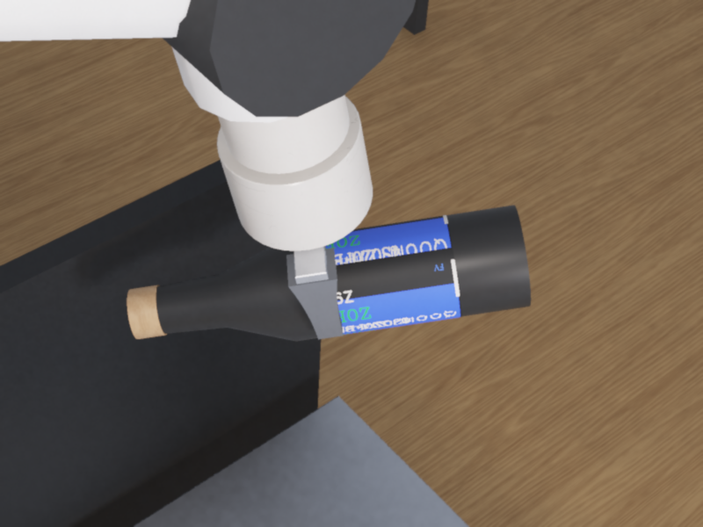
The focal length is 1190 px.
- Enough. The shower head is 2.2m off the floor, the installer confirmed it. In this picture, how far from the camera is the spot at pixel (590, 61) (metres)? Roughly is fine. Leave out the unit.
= 2.38
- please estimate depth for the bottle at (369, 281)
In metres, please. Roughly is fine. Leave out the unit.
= 0.67
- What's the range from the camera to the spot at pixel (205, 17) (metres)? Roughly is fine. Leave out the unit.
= 0.45
